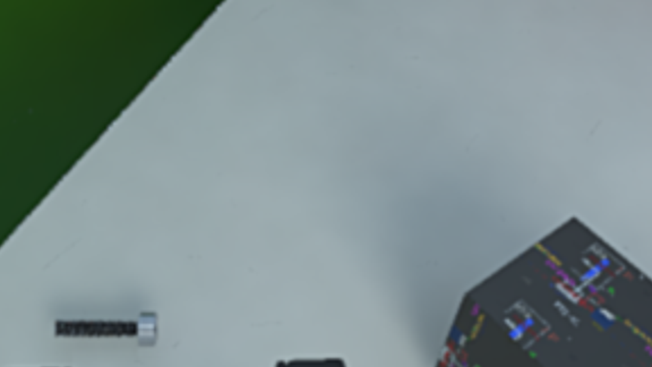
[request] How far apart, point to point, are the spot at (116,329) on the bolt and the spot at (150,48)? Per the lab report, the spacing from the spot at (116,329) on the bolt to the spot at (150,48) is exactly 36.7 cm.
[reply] 36.7 cm
